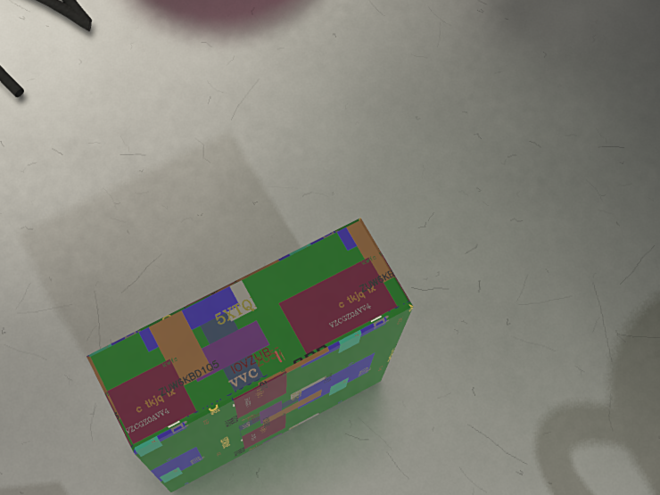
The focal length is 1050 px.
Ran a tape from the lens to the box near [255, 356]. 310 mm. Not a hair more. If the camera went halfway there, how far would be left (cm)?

That comes to 15.5 cm.

